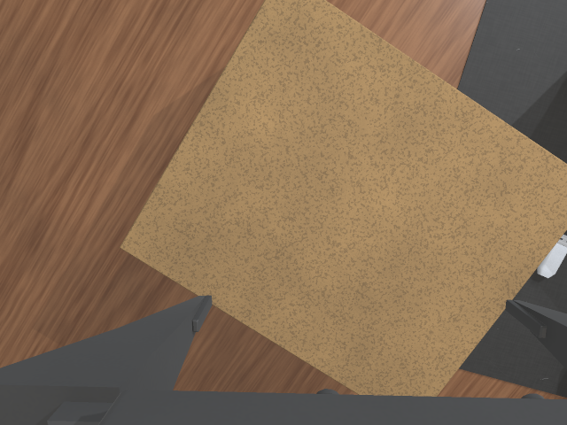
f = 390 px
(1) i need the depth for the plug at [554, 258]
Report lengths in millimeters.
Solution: approximately 335 millimetres
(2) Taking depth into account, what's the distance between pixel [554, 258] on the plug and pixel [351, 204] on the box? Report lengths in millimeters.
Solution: approximately 217 millimetres
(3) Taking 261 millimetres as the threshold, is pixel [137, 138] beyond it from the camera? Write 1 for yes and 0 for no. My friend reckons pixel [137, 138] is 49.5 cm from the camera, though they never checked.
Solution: 1
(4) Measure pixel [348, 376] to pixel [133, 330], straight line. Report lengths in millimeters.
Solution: approximately 197 millimetres
